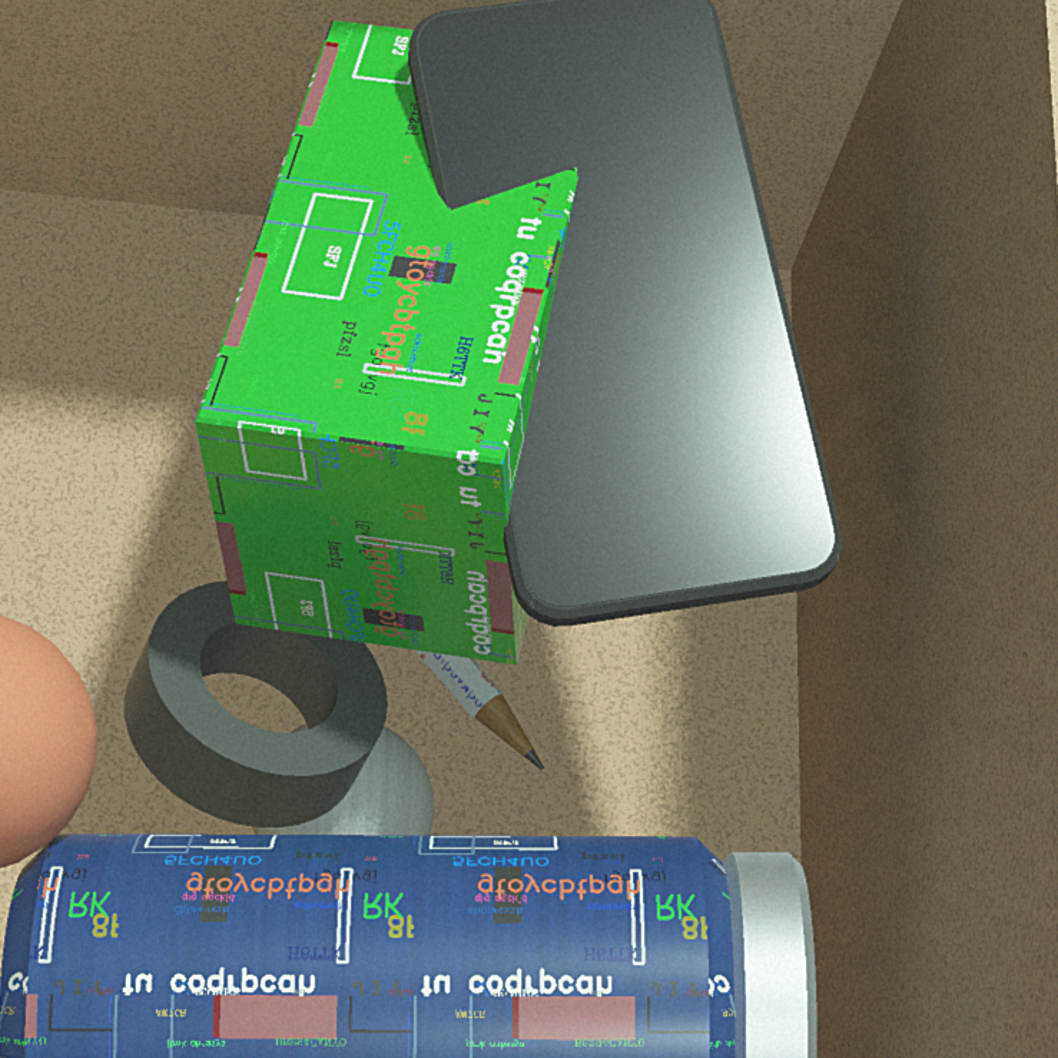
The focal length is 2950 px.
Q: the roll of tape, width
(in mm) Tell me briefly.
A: The roll of tape: about 54 mm.
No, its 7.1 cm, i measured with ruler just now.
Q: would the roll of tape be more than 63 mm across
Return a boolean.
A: true
